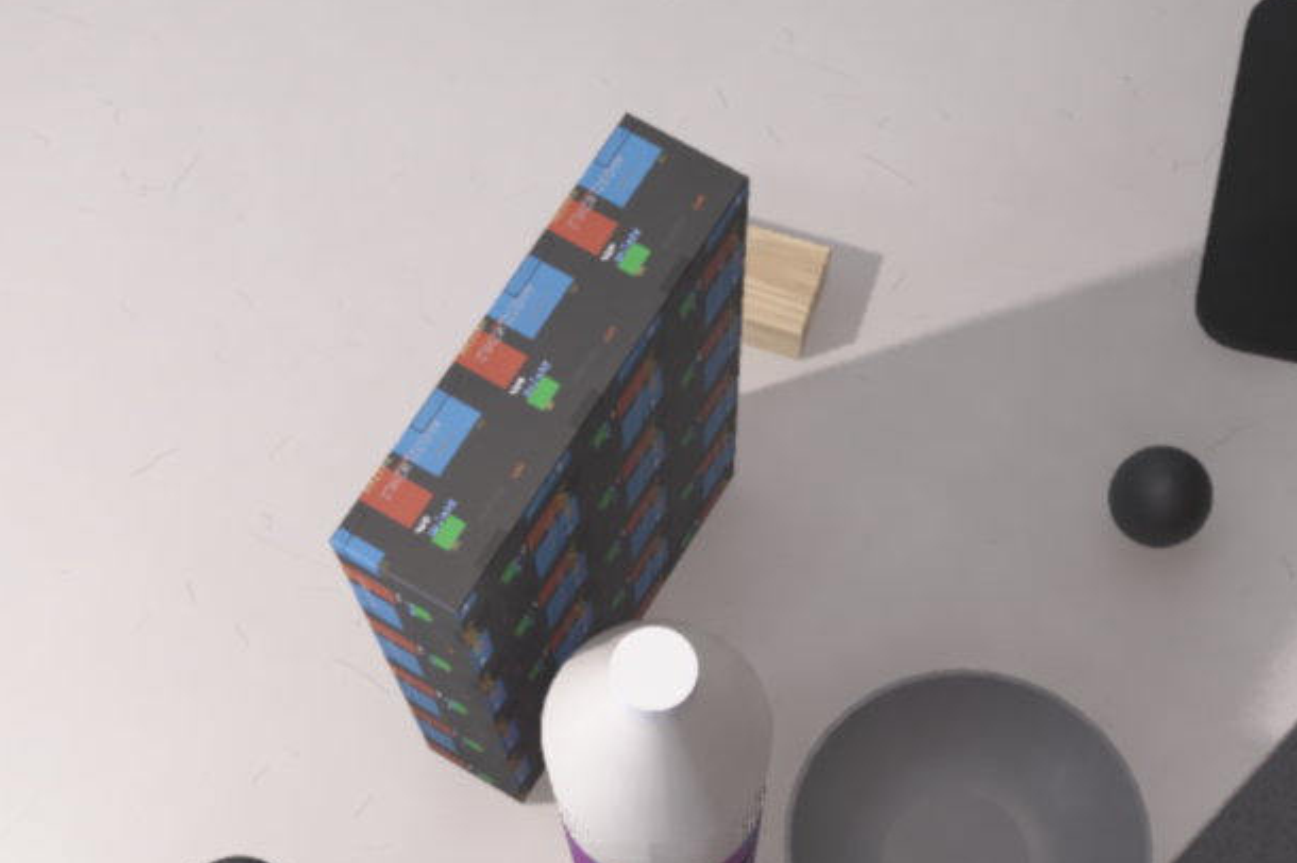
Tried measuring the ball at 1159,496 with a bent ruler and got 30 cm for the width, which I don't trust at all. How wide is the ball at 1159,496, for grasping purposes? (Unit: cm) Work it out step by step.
Distance from the camera: about 100.5 cm
Opposite edges: (1114, 473), (1206, 519)
Size in pixels = sqrt((1206 - 1114)^2 + (519 - 473)^2) = 103 px
Focal length: about 2050 px
Physical size = distance from the camera * size in pixels / focal length = 100.5 * 103 / 2050 = 5.0 cm
